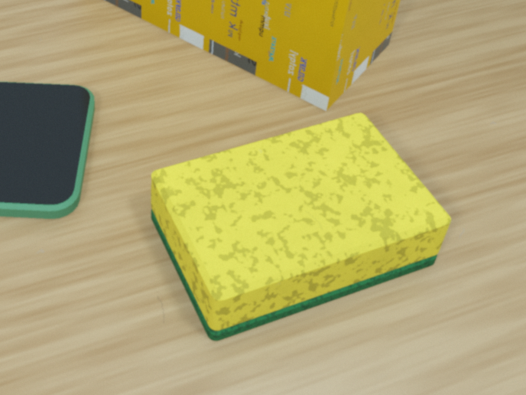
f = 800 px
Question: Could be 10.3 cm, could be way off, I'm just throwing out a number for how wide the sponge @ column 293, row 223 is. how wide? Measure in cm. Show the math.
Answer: Distance ≈ 31.0 cm
Opposite edges: (272, 137), (330, 301)
Apparent span = sqrt((330 - 272)^2 + (301 - 137)^2) = 174 px
True span = distance * apparent span / focal length = 31.0 * 174 / 800 = 6.7 cm
